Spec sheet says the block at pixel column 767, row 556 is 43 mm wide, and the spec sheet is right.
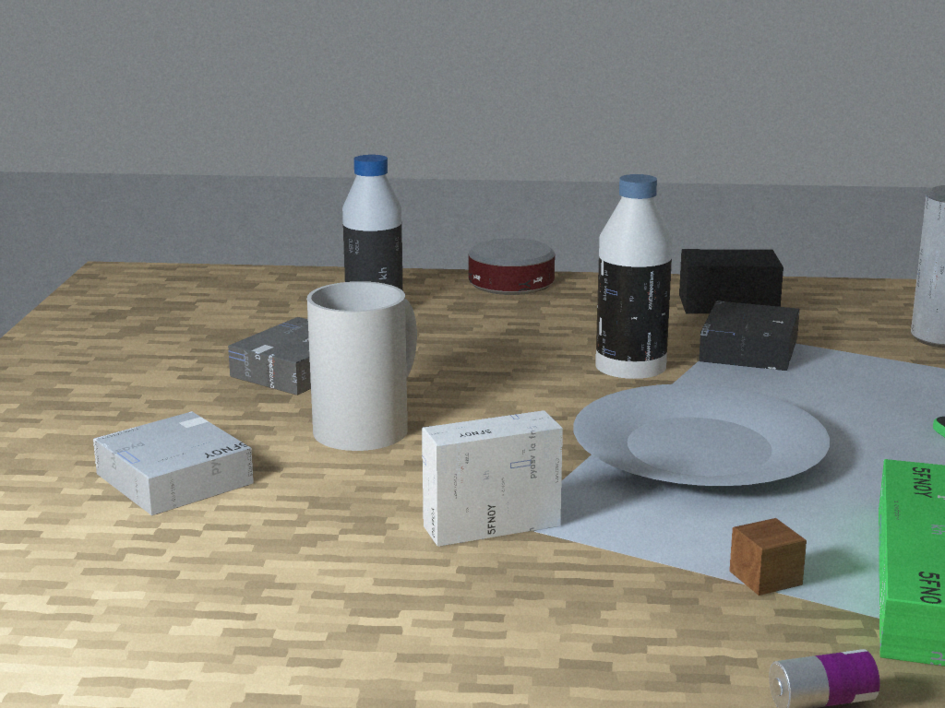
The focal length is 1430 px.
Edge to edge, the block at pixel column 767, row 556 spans 43 mm.
